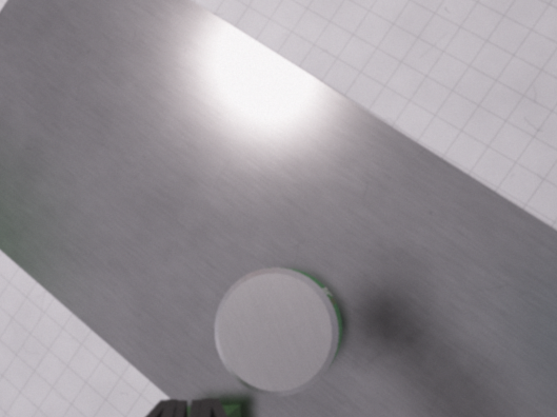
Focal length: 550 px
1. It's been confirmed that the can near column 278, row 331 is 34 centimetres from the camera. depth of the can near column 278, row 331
Using the given value, 34 centimetres.
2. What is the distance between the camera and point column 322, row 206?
The depth is 37.7 centimetres.
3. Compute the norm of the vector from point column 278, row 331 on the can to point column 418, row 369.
9.3 centimetres
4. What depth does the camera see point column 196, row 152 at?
It's 40 centimetres away.
